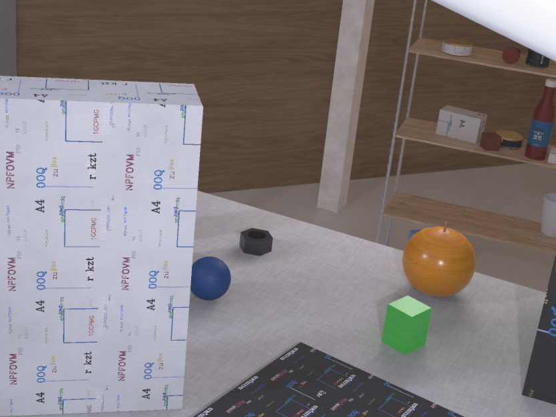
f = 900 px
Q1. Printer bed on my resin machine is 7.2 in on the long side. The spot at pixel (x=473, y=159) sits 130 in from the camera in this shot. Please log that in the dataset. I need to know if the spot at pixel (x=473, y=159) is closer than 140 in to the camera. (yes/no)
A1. yes

